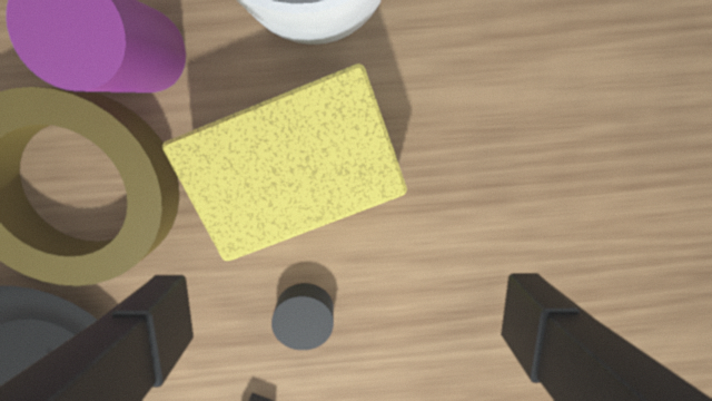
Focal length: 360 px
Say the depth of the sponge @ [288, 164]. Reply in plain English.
The camera sees the sponge @ [288, 164] at a depth of 18.4 cm.

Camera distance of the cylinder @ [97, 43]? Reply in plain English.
The camera sees the cylinder @ [97, 43] at a depth of 14.7 cm.

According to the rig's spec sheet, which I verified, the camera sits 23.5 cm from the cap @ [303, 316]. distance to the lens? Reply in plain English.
The range from the camera to the cap @ [303, 316] is 23.5 cm.

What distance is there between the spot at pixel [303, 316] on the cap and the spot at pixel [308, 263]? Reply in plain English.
The direct distance between the spot at pixel [303, 316] on the cap and the spot at pixel [308, 263] works out to 3.5 cm.

